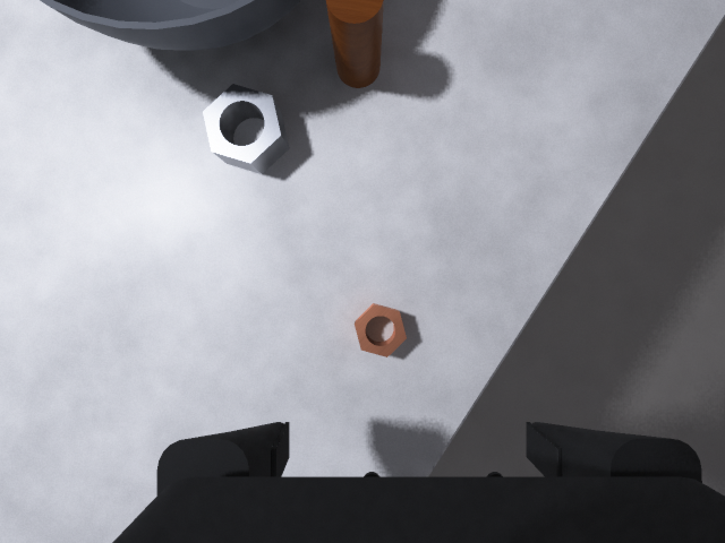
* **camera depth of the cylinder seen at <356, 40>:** 17 cm
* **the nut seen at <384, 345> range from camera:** 20 cm
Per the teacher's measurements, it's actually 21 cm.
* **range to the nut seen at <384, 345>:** 21 cm
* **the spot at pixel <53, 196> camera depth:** 23 cm
